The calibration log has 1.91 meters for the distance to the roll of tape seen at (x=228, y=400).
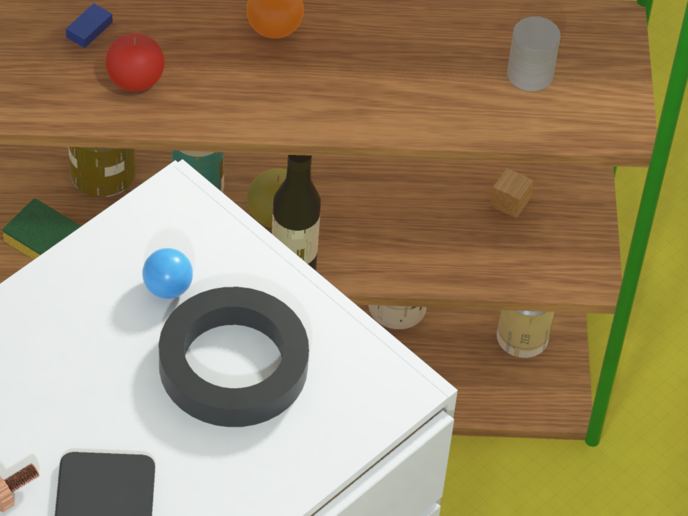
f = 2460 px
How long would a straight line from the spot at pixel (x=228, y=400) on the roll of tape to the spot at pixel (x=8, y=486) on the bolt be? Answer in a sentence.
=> It comes to 0.19 meters.
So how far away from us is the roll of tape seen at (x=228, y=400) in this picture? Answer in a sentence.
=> The camera is 1.91 meters from the roll of tape seen at (x=228, y=400).
